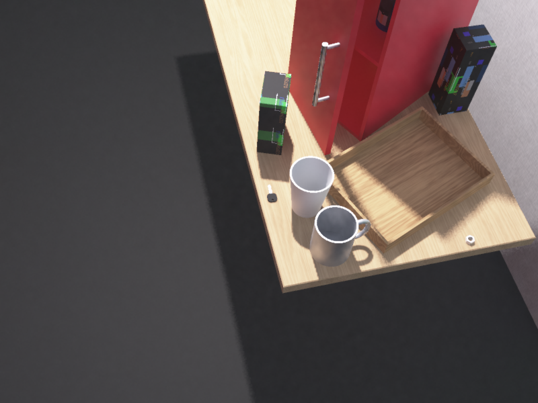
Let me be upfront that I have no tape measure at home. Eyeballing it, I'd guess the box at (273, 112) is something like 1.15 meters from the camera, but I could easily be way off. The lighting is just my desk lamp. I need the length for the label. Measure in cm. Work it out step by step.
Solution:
Depth ≈ 138.3 cm
Edges: (267, 153), (277, 72)
Span in the image = sqrt((277 - 267)^2 + (153 - 72)^2) = 82 px
Focal length ≈ 650 px
Actual span = depth * span in the image / focal length = 138.3 * 82 / 650 = 17.4 cm
